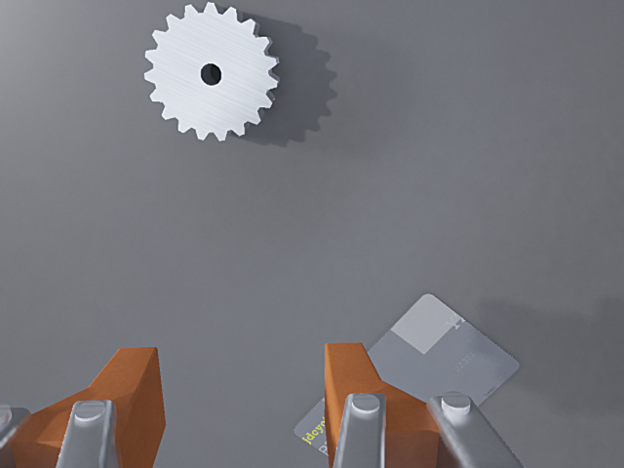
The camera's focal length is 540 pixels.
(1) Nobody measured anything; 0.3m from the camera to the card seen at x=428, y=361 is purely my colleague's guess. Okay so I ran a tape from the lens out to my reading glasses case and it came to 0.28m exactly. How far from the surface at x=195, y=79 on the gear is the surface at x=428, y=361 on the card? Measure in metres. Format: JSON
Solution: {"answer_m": 0.142}
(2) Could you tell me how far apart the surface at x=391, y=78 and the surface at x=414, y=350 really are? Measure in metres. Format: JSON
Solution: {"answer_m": 0.108}
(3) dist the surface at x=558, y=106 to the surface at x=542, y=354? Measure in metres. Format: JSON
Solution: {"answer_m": 0.1}
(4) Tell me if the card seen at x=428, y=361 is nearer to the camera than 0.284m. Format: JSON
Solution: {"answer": true}
